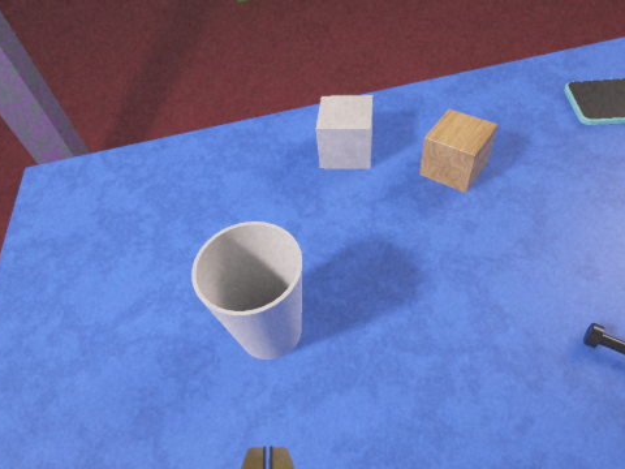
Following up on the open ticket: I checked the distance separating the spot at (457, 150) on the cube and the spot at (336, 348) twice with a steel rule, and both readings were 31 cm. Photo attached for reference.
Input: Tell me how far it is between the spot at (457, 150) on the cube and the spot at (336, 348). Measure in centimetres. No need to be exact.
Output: 31
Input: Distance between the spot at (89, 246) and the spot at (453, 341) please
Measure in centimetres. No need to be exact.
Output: 53
